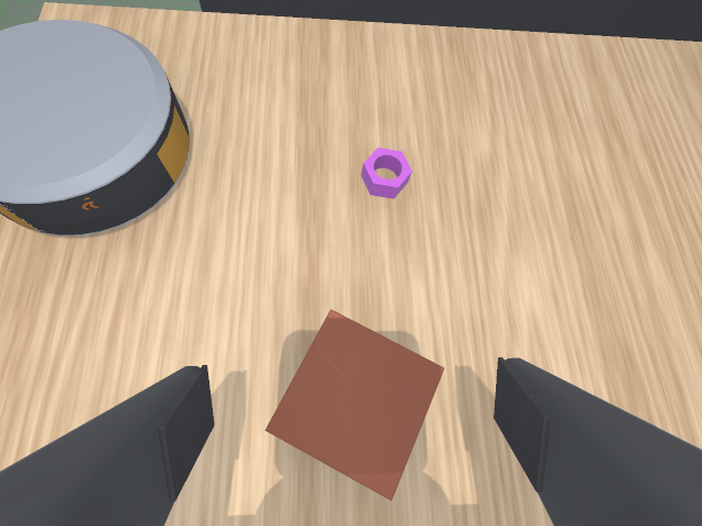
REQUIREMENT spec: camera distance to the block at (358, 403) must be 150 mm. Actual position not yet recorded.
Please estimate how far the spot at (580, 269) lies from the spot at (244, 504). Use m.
0.167
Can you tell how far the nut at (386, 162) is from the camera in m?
0.185
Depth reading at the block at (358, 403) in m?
0.114
